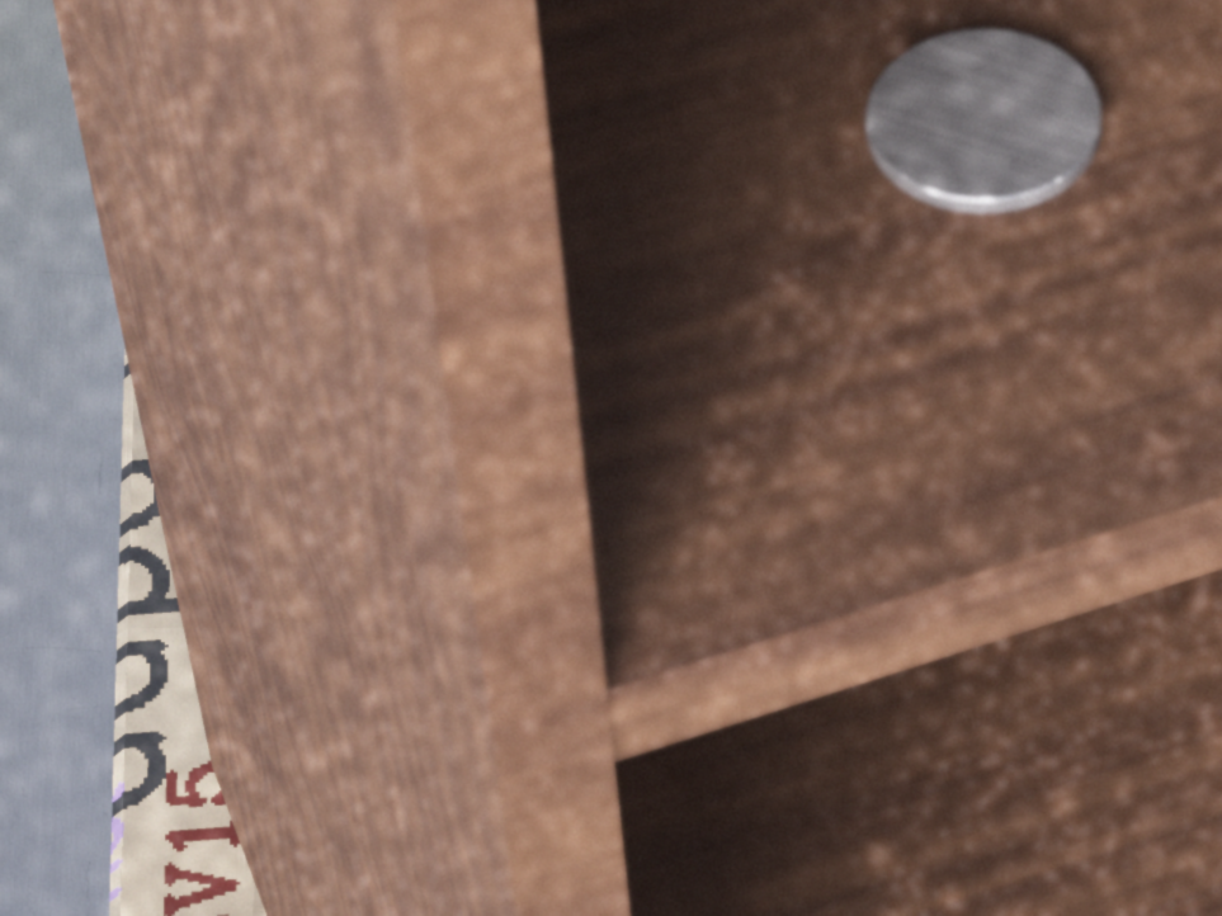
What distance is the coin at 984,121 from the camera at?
49.9 cm.
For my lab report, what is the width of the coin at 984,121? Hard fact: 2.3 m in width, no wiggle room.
I think there's been a mix-up: it looks like 2.3 cm, not 2.3 m.
